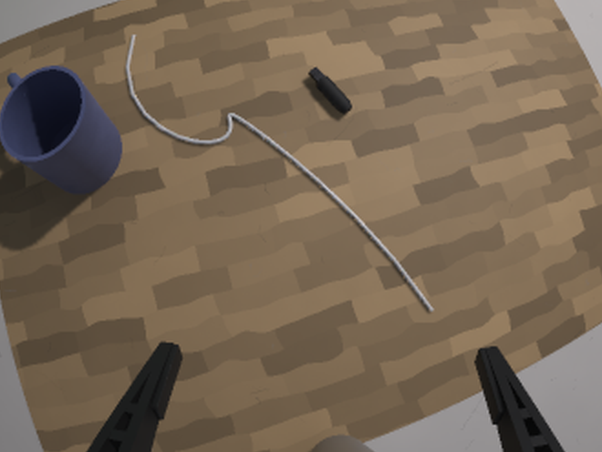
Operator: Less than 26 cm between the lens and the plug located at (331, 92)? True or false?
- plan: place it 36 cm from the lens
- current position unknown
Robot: False.
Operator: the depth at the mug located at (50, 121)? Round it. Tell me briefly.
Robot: Roughly 30 cm from the viewpoint.
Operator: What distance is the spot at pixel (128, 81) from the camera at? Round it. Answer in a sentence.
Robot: I'd estimate 33 cm.
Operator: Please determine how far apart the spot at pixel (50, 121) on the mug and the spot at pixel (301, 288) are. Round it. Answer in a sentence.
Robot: They're about 24 cm apart.
